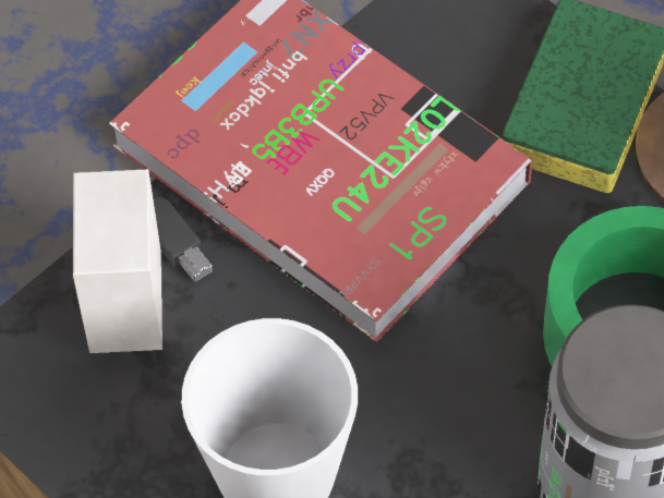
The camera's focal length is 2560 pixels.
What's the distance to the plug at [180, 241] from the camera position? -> 138cm, roughly.
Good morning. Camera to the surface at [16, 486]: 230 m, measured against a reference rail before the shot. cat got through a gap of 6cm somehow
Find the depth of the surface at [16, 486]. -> That 230 m doesn't fit this picture. I'd estimate 230cm.
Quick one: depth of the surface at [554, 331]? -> Roughly 132cm from the viewpoint.
